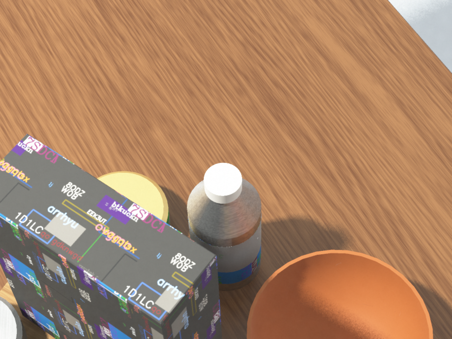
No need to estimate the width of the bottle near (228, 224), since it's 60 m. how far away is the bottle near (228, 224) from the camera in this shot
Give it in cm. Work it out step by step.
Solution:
60 m can't be right, so I'll go by the picture.
Real size ~ 6.0 cm
Edge pixels: (189, 226), (261, 226)
Apparent size = 261 - 189 = 72 px
Focal length ~ 1120 px
Distance from the camera = focal length * real size / apparent size = 1120 * 6.0 / 72 = 93.3 cm
